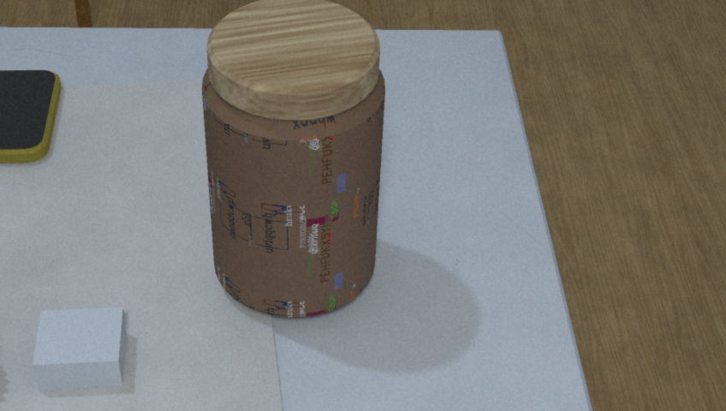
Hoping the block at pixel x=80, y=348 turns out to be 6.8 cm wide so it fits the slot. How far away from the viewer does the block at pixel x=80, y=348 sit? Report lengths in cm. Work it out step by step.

Actual size ≈ 3.4 cm
Edges: (35, 350), (125, 346)
Size in the image = √((125 − 35)² + (350 − 346)²) = 90 px
Focal length ≈ 1150 px
Distance = focal length × actual size ÷ size in the image = 1150 × 3.4 ÷ 90 = 43.4 cm
